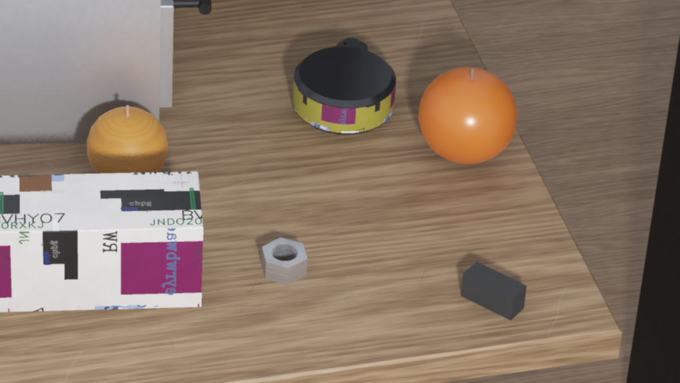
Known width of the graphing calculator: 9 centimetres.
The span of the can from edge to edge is 8 centimetres.
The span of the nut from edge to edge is 3 centimetres.
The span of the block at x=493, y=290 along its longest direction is 5 centimetres.
